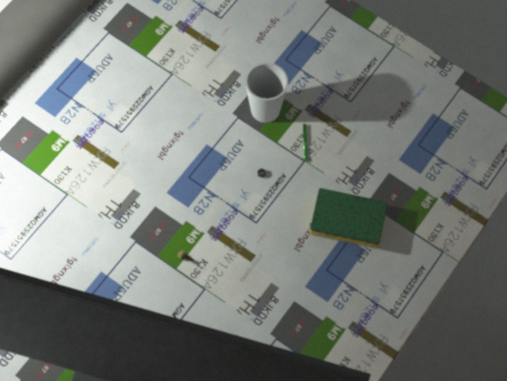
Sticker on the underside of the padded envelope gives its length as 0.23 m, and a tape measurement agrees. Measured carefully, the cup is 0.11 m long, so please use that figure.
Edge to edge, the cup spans 0.07 m.
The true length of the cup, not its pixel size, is 0.11 m.
